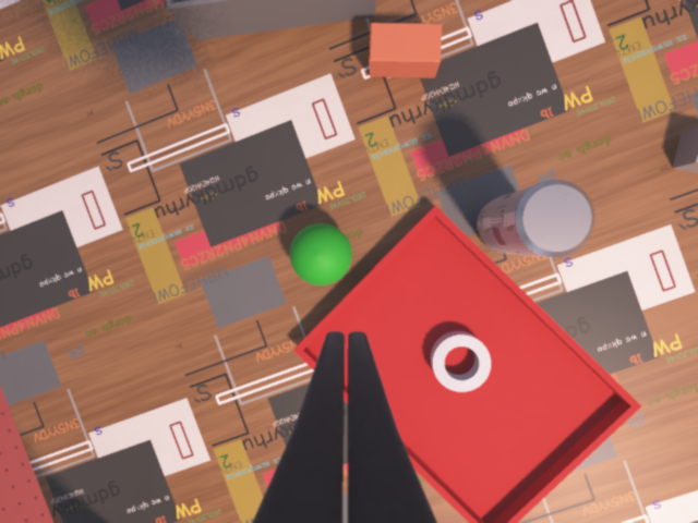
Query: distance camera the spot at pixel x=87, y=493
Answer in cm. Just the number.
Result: 49
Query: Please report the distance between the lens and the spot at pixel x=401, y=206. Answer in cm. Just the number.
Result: 46
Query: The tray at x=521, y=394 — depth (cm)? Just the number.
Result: 45.8
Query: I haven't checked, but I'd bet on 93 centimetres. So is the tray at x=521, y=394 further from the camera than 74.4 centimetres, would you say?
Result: nope
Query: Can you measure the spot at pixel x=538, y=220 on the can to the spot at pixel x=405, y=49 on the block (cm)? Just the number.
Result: 19.6
